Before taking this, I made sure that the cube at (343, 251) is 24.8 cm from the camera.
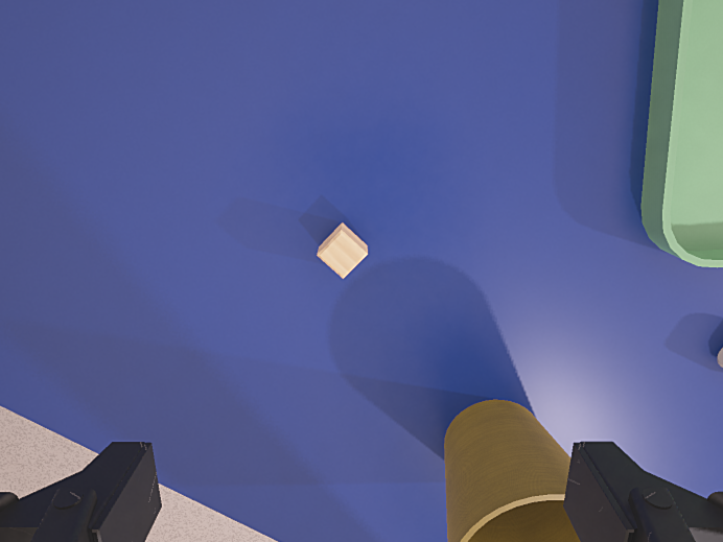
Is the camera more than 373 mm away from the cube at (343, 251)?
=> Nope.
